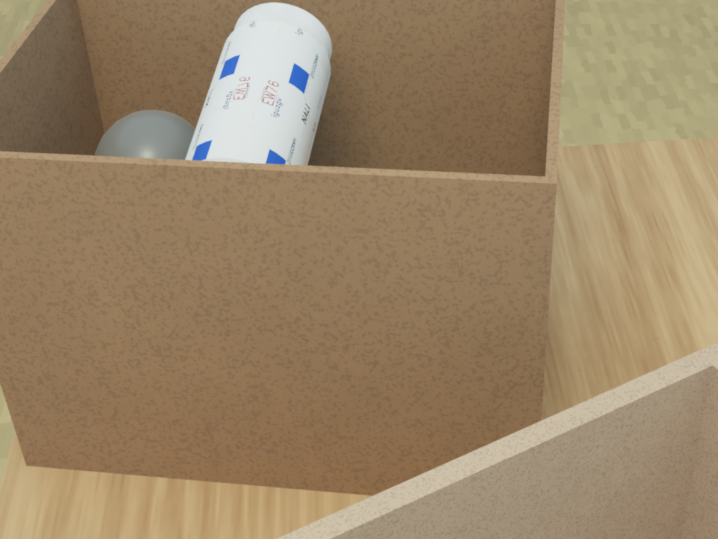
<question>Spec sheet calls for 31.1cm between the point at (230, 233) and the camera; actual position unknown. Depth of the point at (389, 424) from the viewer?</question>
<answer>Approximately 65.4cm.</answer>
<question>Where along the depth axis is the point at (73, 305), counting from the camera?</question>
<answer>Approximately 63.4cm.</answer>
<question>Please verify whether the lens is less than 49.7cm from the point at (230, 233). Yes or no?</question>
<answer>No.</answer>
